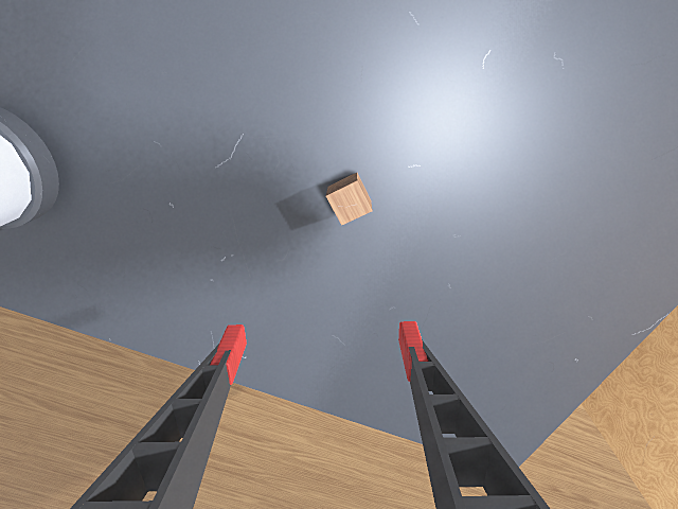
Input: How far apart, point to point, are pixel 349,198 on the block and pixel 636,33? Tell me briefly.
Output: Just about 20.3 centimeters.
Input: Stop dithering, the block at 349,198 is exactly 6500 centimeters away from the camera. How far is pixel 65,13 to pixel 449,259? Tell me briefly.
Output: Around 31.3 centimeters, point to point.
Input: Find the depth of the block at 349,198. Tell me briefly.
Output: 6500 centimeters can't be right. It looks like about 26.2 centimeters.
